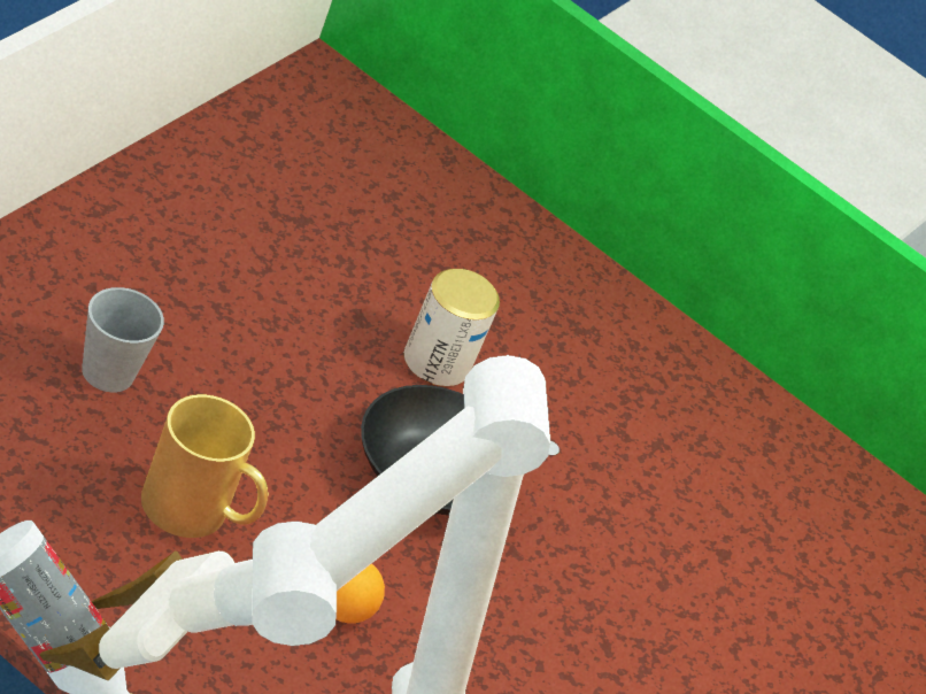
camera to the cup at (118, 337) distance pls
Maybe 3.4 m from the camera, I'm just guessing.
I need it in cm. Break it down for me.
True size ≈ 10.4 cm
Edges: (117, 391), (129, 288)
Size in the image = √((129 − 117)² + (391 − 288)²) = 104 px
Focal length ≈ 2960 px
Distance = focal length × true size ÷ size in the image = 2960 × 10.4 ÷ 104 = 296.0 cm
